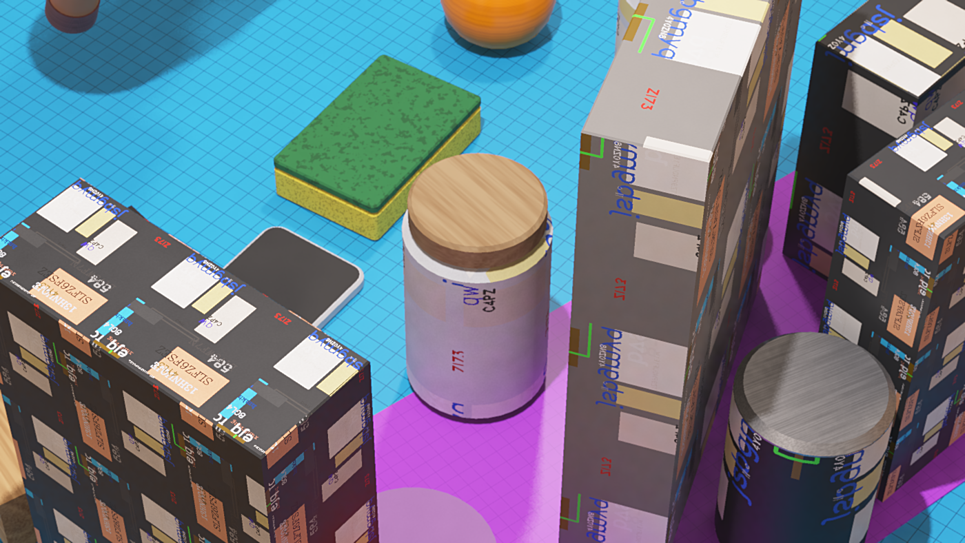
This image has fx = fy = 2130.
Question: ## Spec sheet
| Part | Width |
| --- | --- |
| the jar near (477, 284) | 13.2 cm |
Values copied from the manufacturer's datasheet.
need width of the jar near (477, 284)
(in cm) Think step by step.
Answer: Physical size ≈ 13.2 cm (your figure)
So the width is 13.2 cm.
